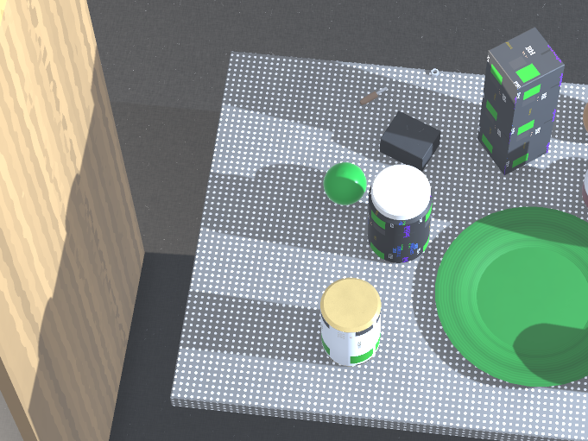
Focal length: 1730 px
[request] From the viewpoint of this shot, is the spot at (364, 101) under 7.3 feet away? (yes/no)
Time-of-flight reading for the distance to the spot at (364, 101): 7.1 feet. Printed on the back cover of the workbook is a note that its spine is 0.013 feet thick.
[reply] Yes
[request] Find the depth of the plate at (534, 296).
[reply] About 6.7 feet
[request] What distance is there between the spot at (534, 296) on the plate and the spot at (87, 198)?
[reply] About 2.1 feet
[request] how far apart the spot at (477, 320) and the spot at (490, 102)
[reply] About 0.8 feet
